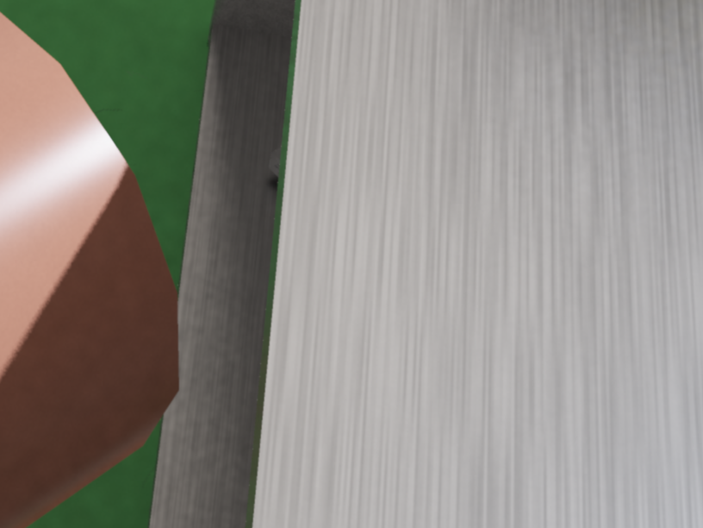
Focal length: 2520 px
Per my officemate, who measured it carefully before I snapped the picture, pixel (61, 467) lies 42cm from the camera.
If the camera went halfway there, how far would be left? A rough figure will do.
21cm
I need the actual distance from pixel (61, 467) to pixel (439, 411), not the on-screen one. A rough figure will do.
9cm
